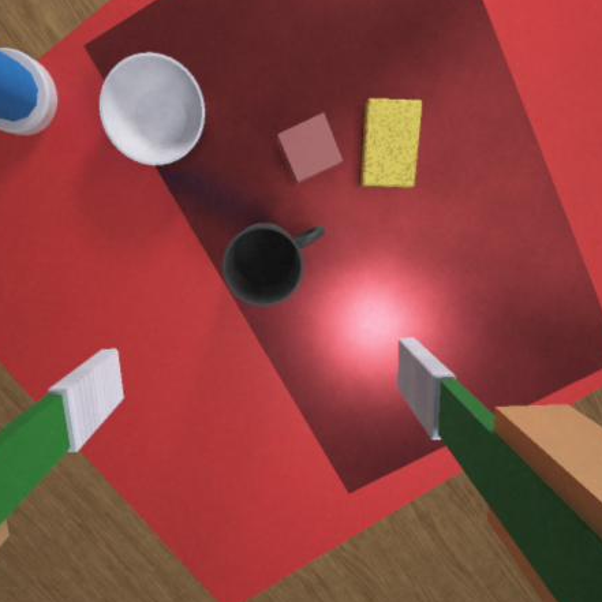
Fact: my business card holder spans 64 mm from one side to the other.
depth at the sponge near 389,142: 498 mm.
